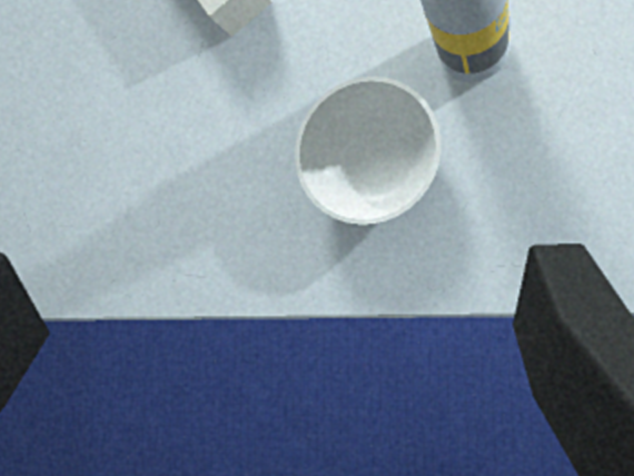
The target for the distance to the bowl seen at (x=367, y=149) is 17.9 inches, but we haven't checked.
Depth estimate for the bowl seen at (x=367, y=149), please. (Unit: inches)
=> 13.5 inches
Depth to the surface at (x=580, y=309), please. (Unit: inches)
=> 2.8 inches
